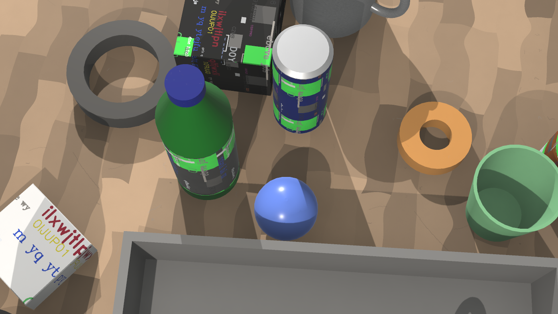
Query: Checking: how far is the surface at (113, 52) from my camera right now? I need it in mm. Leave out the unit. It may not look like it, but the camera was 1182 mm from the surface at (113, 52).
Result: 1182
